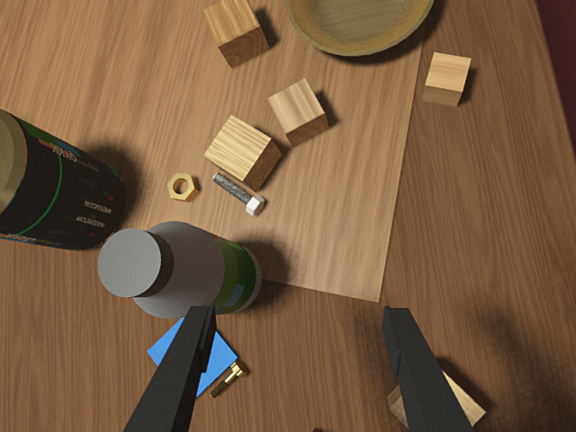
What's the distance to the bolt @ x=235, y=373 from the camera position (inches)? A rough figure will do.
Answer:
12 in
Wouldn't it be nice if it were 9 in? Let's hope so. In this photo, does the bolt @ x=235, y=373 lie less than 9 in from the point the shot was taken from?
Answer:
no
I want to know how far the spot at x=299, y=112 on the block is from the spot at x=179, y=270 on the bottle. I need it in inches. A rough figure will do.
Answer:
6 in
